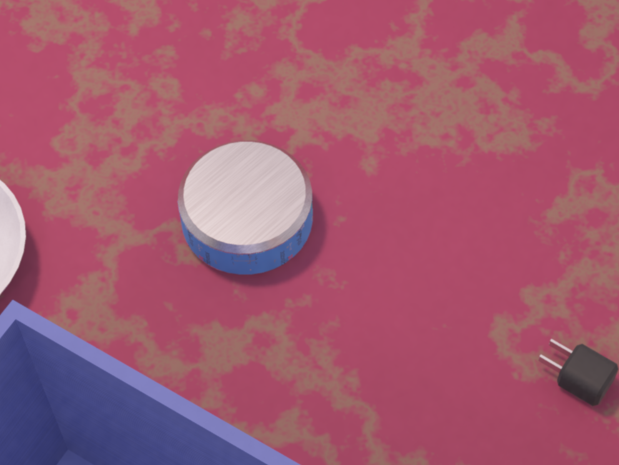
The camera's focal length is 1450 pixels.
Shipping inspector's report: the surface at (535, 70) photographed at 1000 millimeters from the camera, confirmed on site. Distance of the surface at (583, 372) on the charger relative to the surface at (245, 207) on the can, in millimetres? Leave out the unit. 229
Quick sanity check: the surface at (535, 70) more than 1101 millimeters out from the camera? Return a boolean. false
